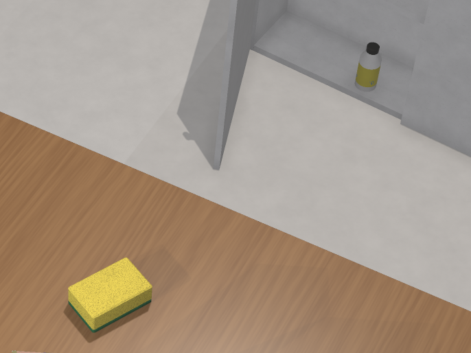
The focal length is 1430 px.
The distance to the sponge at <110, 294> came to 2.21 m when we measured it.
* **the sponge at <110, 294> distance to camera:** 2.21 m
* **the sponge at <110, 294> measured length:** 0.12 m
